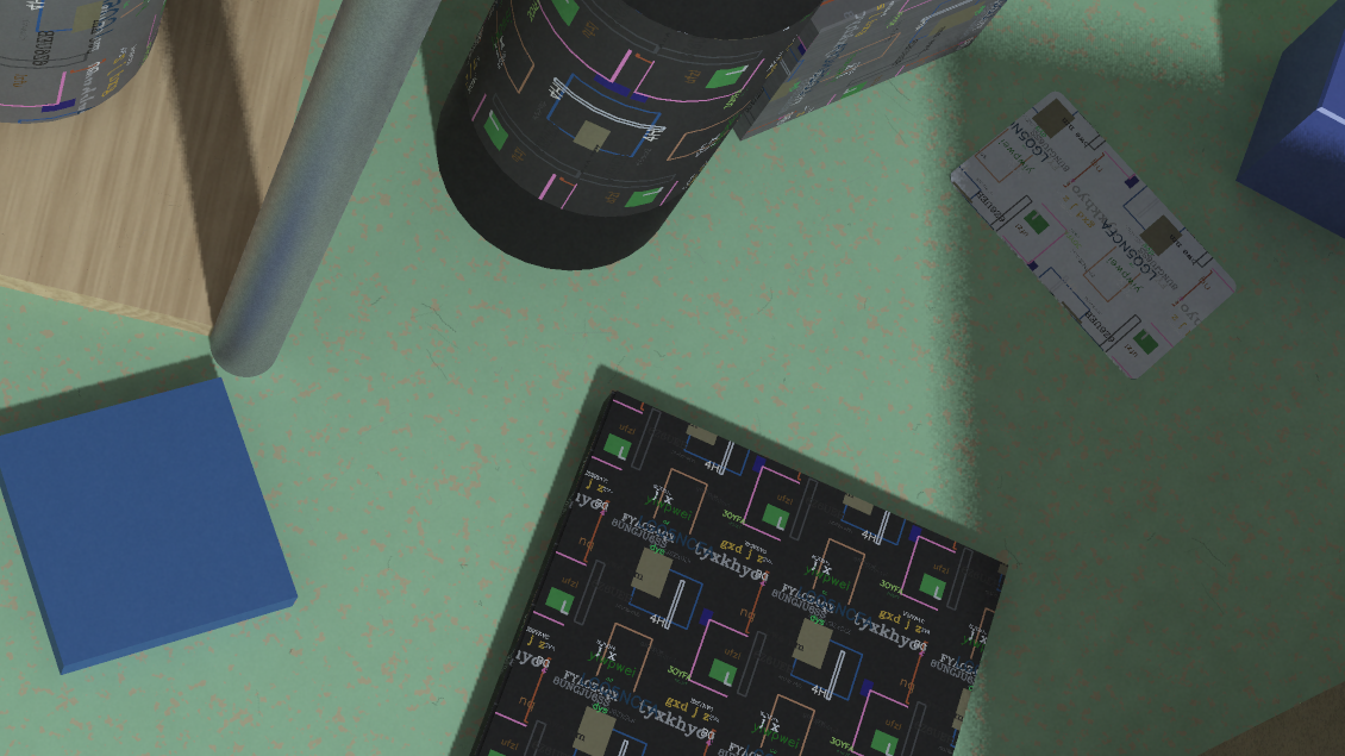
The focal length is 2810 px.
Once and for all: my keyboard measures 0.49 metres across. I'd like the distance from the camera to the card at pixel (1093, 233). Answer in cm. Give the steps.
Actual span ≈ 8.5 cm
Edge pixels: (1002, 132), (1185, 334)
Span in pixels = √((1185 − 1002)² + (334 − 132)²) = 273 px
Depth = focal length × actual span ÷ span in pixels = 2810 × 8.5 ÷ 273 = 87.5 cm
